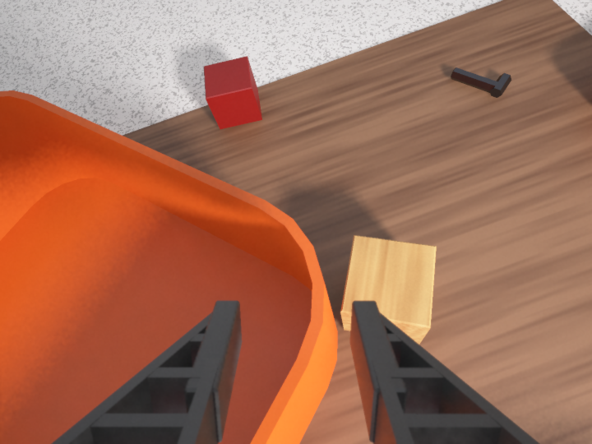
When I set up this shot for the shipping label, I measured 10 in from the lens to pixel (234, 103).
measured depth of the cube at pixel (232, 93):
10 in
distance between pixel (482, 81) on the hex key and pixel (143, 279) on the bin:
9 in
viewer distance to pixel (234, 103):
10 in
